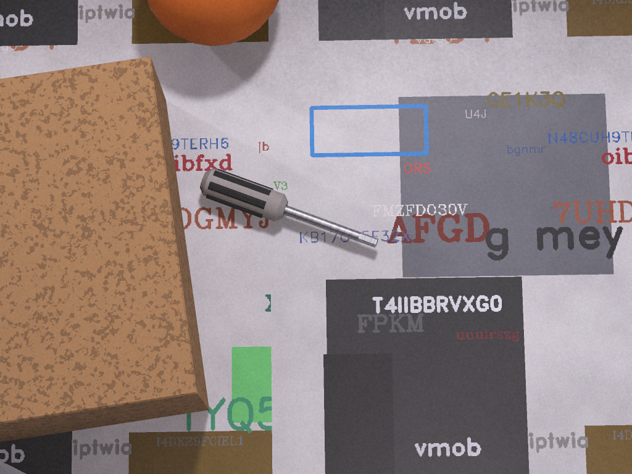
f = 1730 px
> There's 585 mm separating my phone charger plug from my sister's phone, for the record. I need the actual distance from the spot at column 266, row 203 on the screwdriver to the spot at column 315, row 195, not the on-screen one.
31 mm.
